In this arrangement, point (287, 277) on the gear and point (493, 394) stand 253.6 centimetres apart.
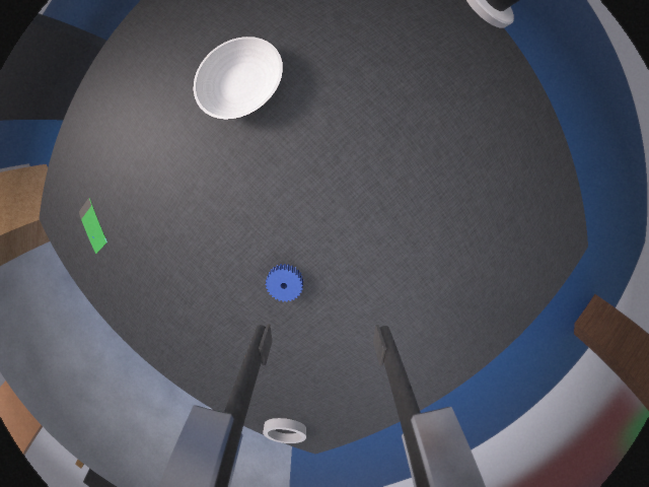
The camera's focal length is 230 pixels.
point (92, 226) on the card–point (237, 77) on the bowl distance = 34 centimetres
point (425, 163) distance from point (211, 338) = 38.9 centimetres
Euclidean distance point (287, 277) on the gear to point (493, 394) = 253.6 centimetres
